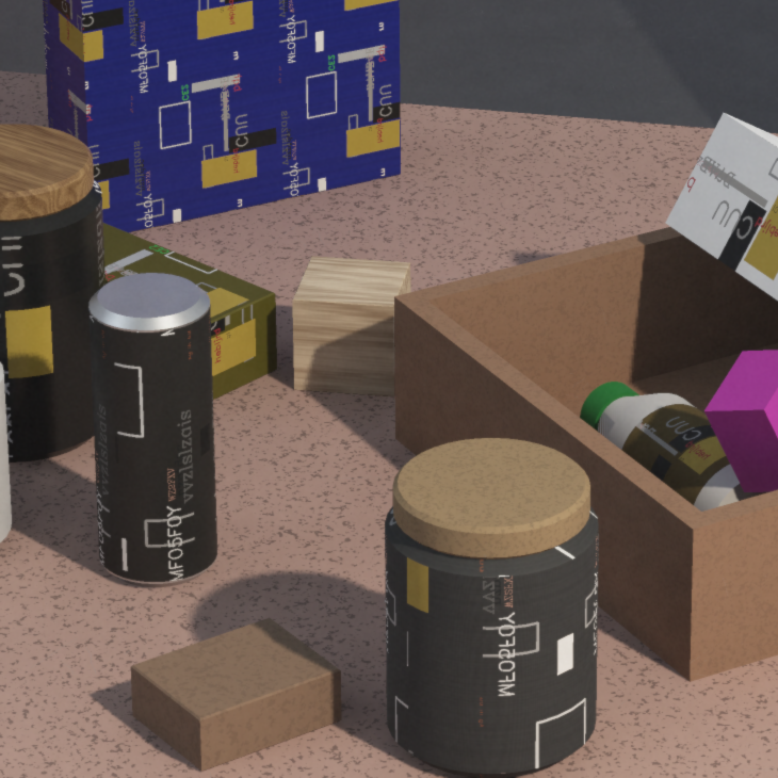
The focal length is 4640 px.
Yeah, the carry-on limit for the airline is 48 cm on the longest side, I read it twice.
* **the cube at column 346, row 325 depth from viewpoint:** 222 cm
